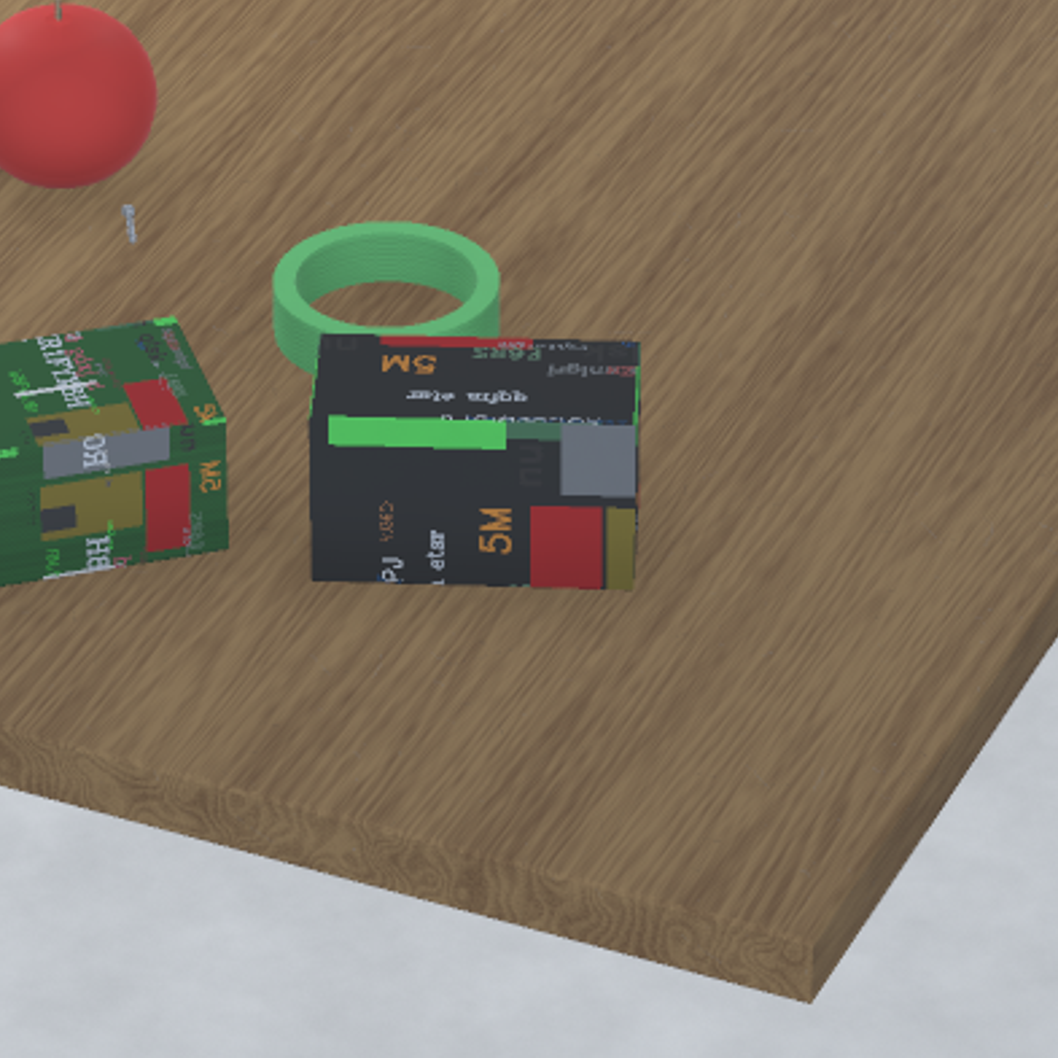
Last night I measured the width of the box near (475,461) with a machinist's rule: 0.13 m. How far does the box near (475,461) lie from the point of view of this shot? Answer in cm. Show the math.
True size ≈ 13.0 cm, as given
Edges: (312, 457), (640, 465)
Size in the image = √((640 - 312)² + (465 - 457)²) = 328 px
Focal length ≈ 7100 px
Distance = focal length · true size / size in the image = 7100 · 13.0 / 328 = 281.4 cm
